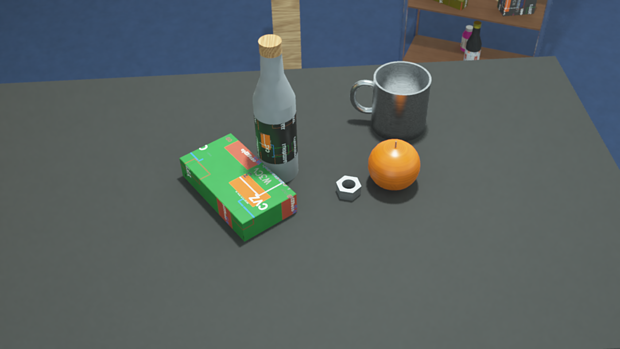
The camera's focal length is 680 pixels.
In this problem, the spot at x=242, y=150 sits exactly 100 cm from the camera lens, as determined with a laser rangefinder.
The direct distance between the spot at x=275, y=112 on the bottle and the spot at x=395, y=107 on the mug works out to 20.5 cm.
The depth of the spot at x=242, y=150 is 100 cm.
